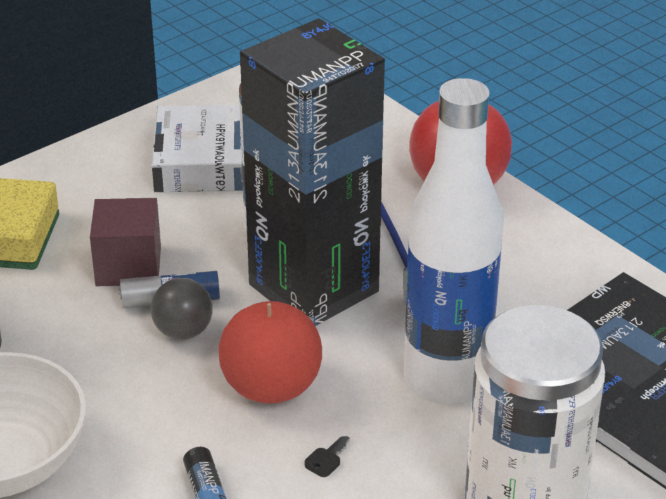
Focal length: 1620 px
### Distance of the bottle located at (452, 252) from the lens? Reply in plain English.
Estimated at 39.8 inches.

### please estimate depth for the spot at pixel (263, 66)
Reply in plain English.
Looks like 41.4 inches.

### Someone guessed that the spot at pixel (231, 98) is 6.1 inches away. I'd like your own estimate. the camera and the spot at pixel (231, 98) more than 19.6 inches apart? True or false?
True

